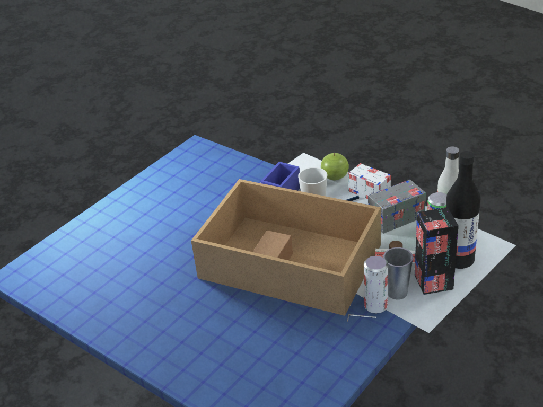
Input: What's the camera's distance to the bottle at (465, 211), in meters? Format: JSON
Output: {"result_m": 1.83}
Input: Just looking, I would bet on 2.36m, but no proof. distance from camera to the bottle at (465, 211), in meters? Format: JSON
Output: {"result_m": 1.83}
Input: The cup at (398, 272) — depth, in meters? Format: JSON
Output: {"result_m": 1.81}
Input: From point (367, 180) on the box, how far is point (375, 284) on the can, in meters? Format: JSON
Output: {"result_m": 0.43}
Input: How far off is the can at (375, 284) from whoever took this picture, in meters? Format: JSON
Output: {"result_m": 1.78}
